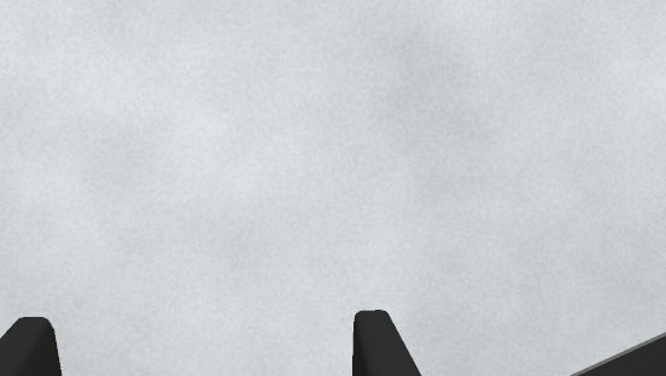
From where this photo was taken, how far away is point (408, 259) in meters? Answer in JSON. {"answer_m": 0.178}
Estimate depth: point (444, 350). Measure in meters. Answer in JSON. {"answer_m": 0.182}
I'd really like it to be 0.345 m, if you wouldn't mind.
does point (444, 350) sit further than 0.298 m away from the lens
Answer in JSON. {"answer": false}
